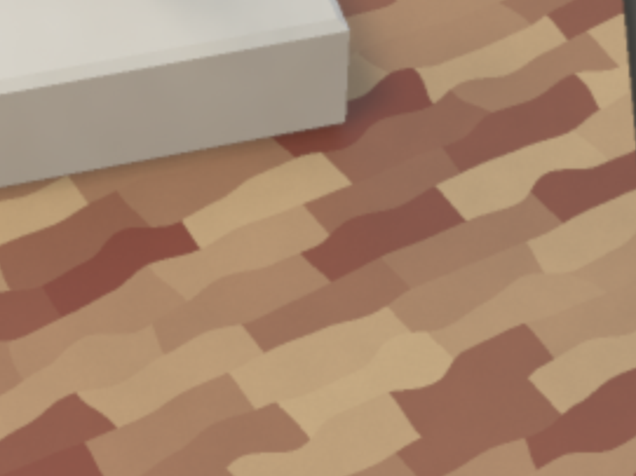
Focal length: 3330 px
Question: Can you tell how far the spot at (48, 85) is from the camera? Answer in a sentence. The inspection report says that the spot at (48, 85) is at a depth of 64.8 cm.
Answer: It's 64.8 cm.

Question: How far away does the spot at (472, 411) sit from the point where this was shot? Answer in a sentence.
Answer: The depth is 63.1 cm.

